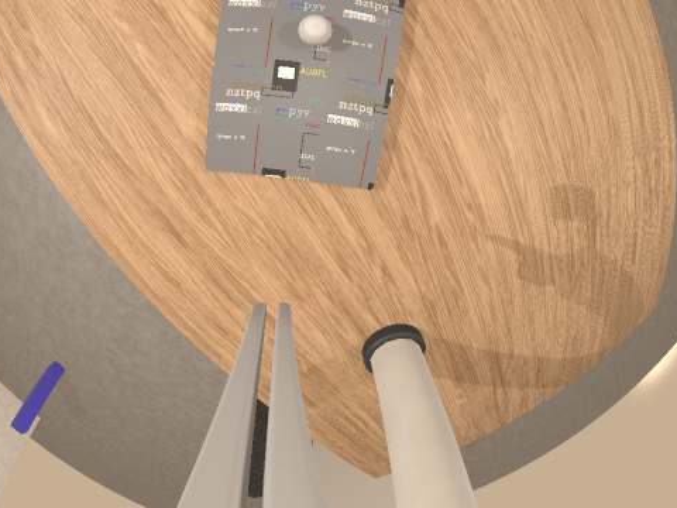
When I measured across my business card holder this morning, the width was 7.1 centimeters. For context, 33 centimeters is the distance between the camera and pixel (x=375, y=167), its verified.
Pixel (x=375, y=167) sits 33 centimeters from the camera.
